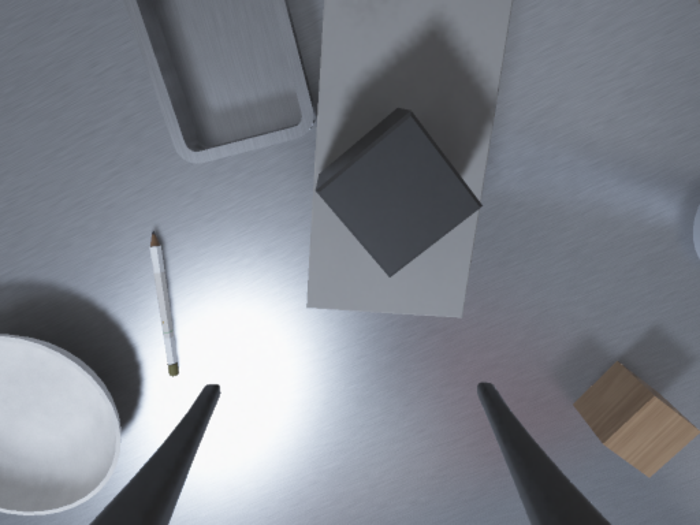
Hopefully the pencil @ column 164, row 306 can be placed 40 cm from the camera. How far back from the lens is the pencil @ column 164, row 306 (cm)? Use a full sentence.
Relative to the camera, the pencil @ column 164, row 306 sits at a depth of 34.7 centimetres.
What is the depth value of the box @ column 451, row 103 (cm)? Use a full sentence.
In camera coordinates, the box @ column 451, row 103 has a depth of 23.4 centimetres.
